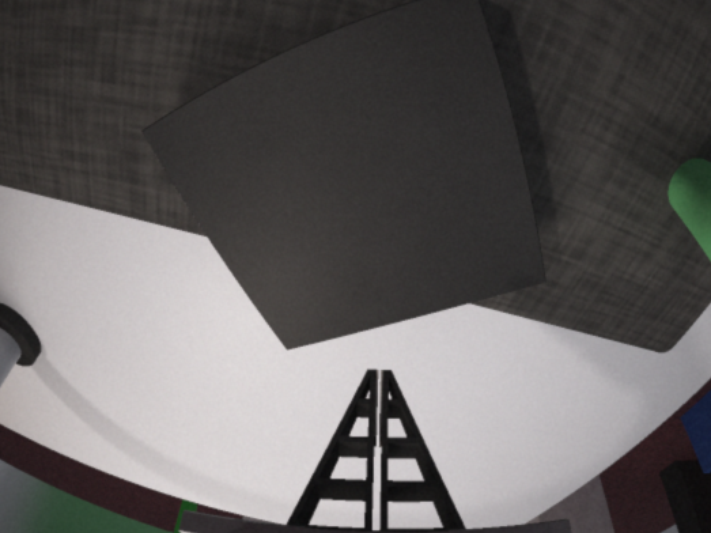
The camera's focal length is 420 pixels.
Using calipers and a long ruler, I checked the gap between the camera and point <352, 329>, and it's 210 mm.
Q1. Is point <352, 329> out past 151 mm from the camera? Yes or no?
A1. yes

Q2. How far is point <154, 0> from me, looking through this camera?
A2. 151 mm

